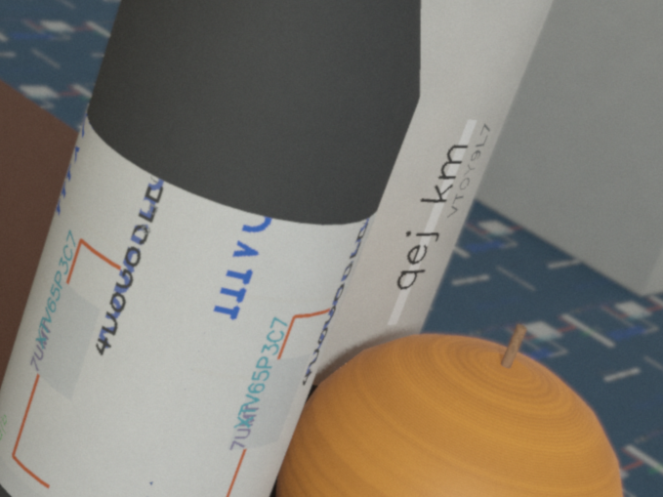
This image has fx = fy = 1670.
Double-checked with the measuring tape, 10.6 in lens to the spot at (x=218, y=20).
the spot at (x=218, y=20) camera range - 10.6 in
